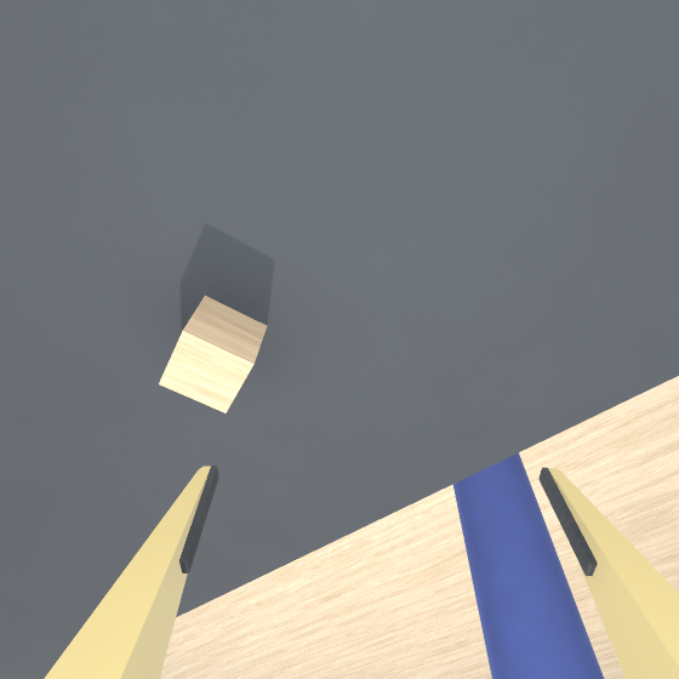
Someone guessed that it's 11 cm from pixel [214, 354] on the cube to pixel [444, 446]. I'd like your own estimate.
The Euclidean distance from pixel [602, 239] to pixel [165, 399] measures 22 cm.
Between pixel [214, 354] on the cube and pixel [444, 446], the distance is 14 cm.
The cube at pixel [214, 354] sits 20 cm from the camera.
